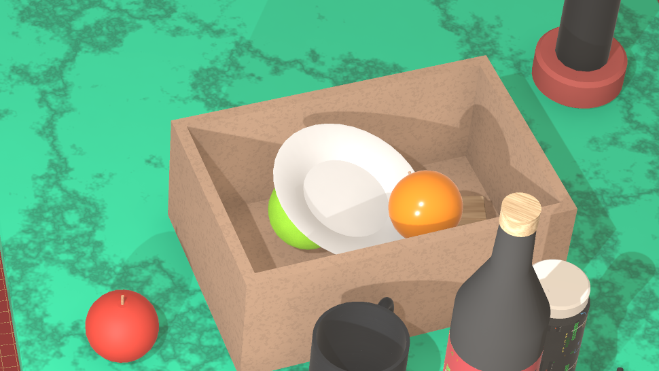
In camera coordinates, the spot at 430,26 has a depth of 2.38 meters.
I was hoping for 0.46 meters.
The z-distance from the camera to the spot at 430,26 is 2.38 meters.
